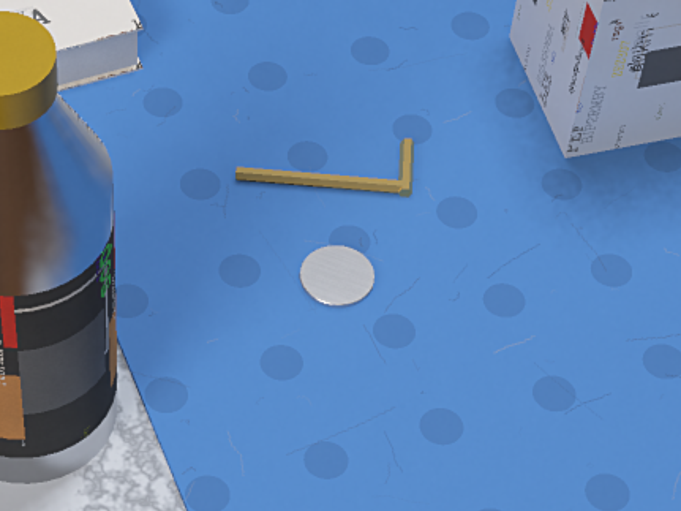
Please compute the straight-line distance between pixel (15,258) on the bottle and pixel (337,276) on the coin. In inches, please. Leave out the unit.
6.6
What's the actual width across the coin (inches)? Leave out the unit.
1
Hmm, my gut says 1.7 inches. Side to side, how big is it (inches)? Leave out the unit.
1
